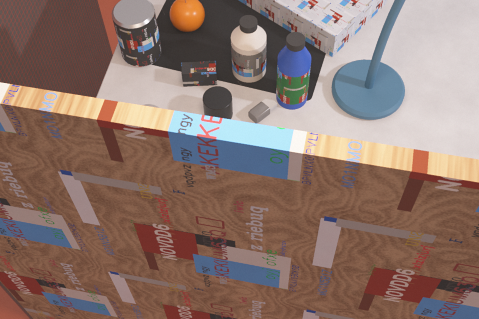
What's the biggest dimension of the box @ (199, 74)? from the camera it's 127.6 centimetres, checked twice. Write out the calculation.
Depth = 127.6 cm (given)
Opposite edges: (181, 74), (216, 73)
Apparent size = √((216 - 181)² + (74 - 73)²) = 35 px
Focal length ≈ 670 px
Real size = depth × apparent size / focal length = 127.6 × 35 / 670 = 6.7 cm
